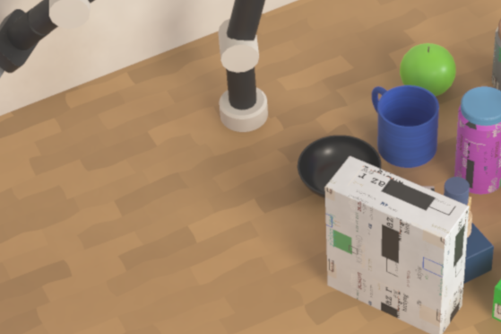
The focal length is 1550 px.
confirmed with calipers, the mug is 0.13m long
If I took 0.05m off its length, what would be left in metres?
That comes to 0.08m.
